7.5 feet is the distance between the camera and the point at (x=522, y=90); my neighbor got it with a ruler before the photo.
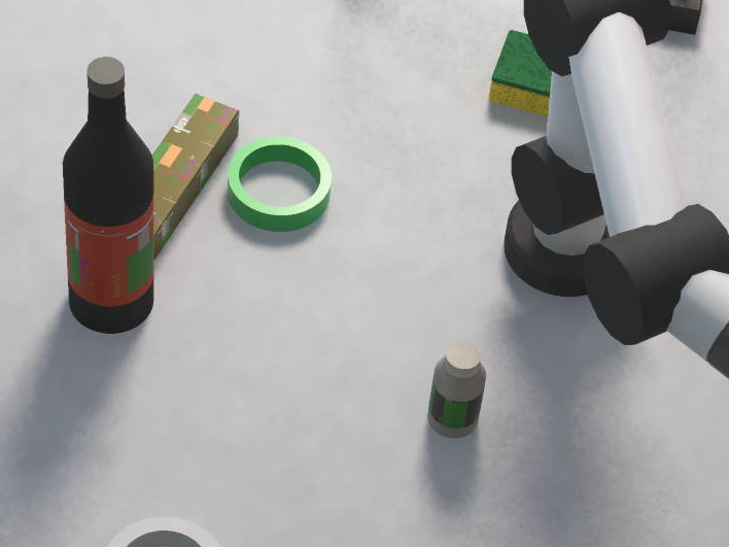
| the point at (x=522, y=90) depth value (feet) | 7.5 |
